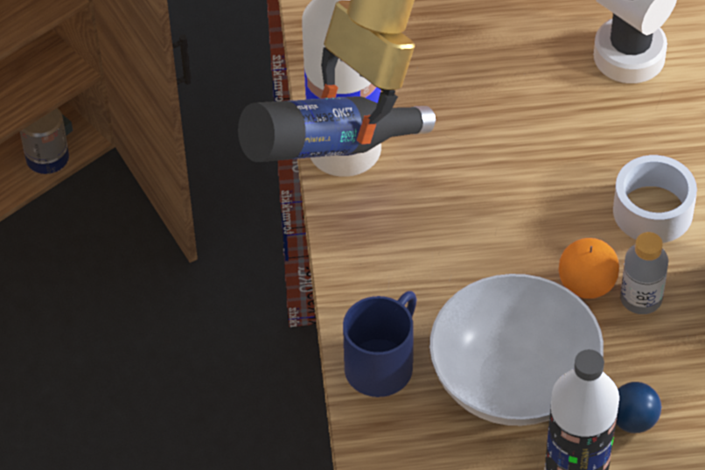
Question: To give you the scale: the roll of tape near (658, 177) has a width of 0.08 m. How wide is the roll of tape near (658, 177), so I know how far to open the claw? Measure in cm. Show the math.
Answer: Real span = 8.0 cm (given)
There's nothing to calculate: the width is 8.0 cm.
